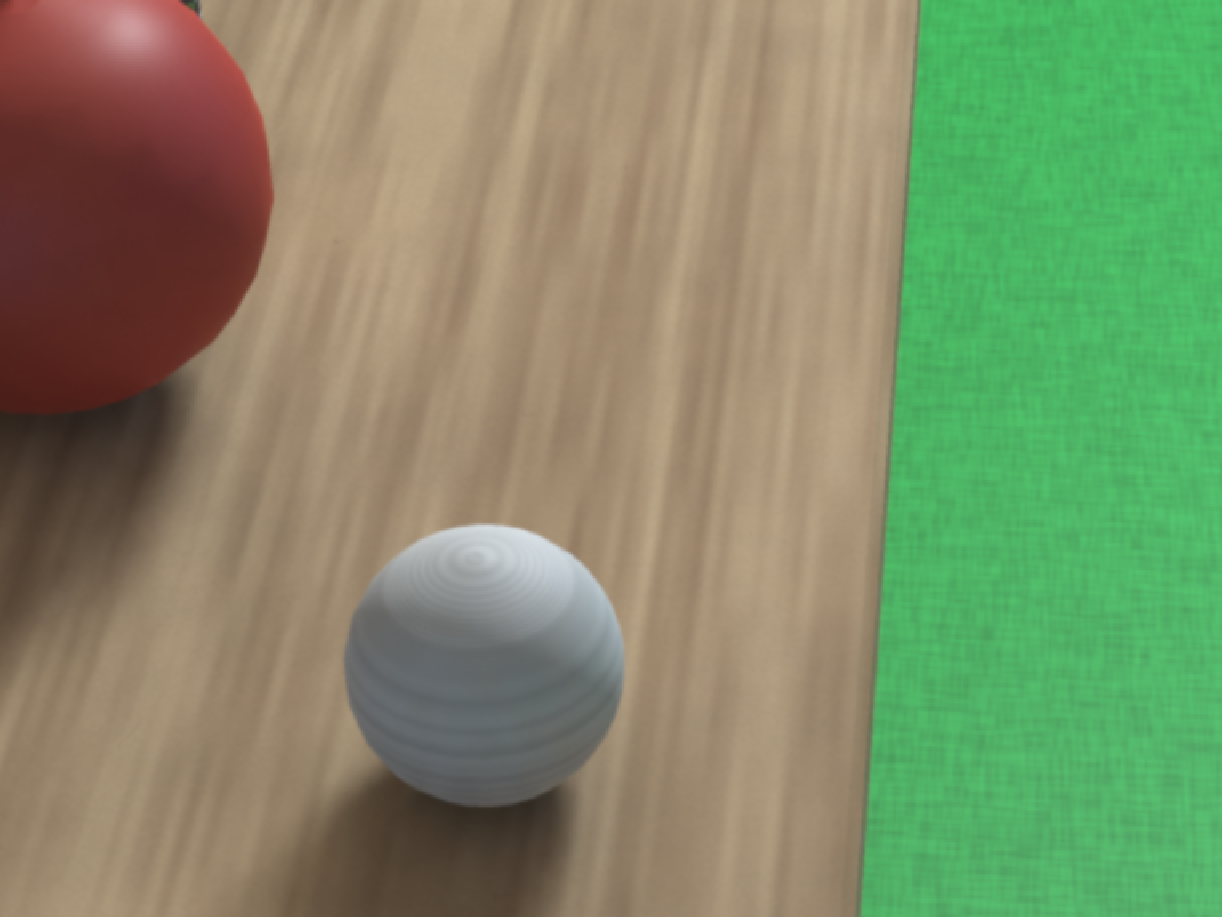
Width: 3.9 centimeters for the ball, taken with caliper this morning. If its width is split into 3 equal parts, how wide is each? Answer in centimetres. 1.3 centimeters
